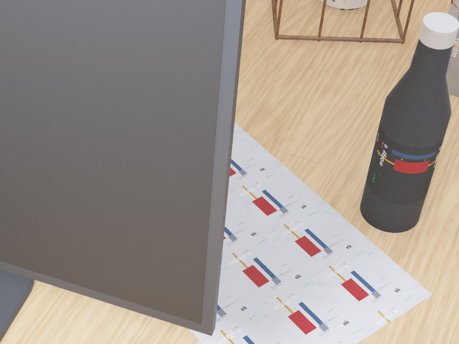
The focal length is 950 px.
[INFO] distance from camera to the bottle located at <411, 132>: 33.4 in
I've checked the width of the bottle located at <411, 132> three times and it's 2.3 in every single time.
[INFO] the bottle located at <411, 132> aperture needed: 2.3 in
